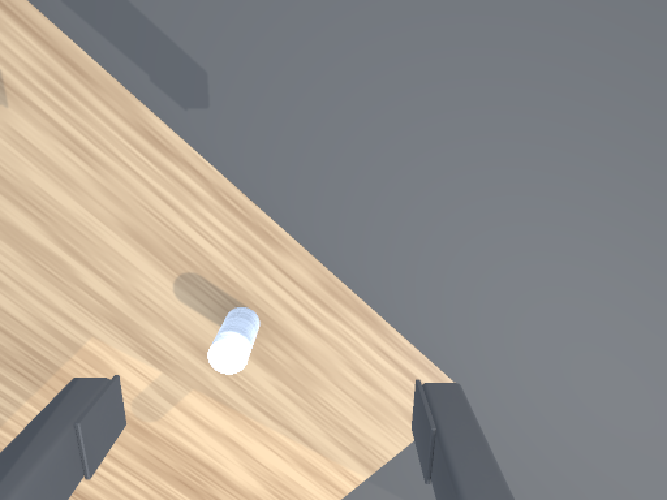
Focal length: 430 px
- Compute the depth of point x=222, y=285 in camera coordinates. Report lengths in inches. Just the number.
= 11
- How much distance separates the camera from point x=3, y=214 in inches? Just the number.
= 10.5
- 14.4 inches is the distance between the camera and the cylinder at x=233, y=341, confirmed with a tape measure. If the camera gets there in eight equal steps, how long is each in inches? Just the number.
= 1.8
